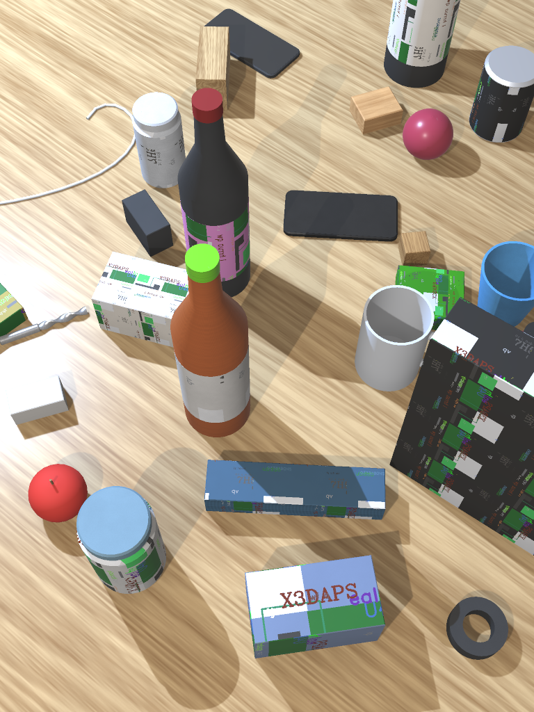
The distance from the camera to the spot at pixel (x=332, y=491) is 960 millimetres.
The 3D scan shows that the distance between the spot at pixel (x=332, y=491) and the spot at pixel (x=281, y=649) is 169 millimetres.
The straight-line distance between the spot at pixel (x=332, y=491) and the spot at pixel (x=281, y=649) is 169 millimetres.
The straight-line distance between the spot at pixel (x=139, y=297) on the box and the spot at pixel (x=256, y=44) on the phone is 495 millimetres.
